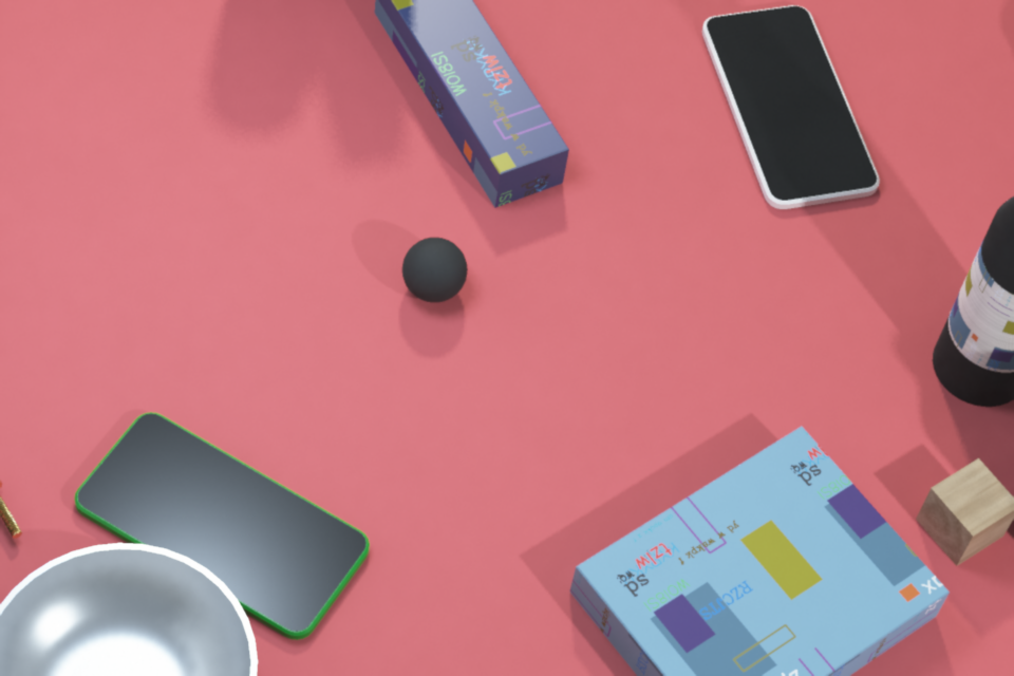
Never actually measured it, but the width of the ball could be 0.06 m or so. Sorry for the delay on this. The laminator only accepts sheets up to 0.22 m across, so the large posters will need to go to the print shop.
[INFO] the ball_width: 0.04 m
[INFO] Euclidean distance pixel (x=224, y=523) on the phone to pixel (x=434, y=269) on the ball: 0.2 m
